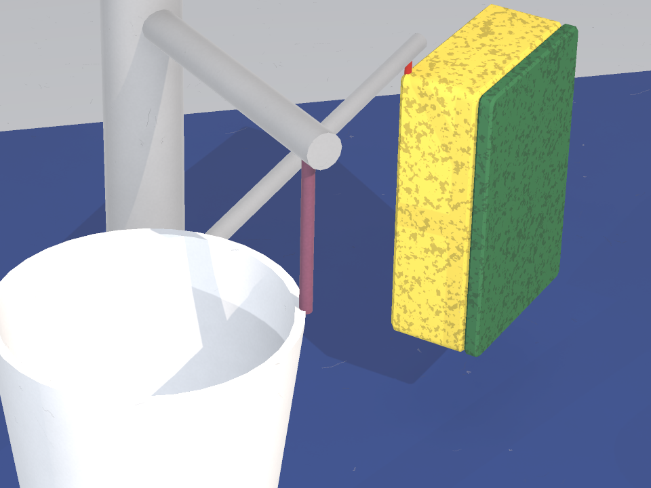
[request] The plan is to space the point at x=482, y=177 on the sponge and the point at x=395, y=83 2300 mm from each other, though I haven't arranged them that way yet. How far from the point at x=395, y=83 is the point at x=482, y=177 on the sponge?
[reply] about 1820 mm
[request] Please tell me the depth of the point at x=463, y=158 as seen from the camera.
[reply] about 946 mm
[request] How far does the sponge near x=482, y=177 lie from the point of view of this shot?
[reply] about 946 mm
